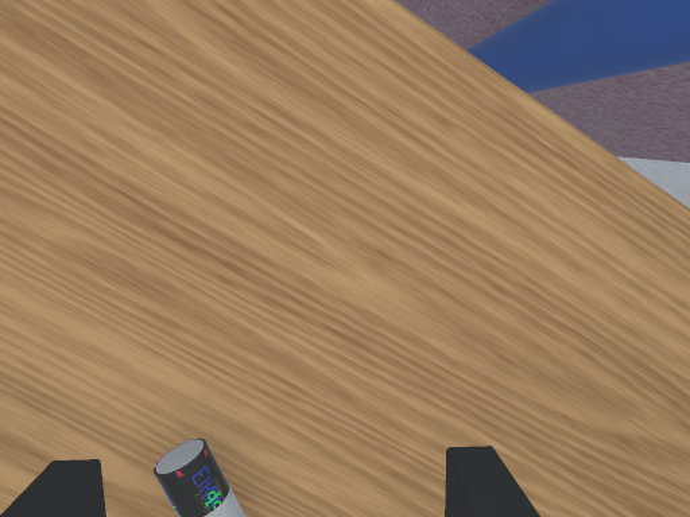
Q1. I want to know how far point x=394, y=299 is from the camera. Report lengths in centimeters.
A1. 33 centimeters

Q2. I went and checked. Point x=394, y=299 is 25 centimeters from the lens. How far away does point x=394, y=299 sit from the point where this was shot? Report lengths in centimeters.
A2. 25 centimeters

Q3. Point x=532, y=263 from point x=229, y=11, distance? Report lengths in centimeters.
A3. 17 centimeters

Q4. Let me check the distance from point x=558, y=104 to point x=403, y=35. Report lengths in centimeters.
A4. 69 centimeters

